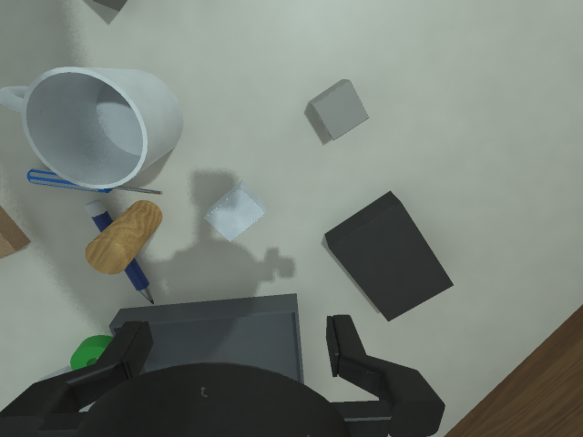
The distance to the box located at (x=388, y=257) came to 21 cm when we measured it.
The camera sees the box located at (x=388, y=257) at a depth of 21 cm.
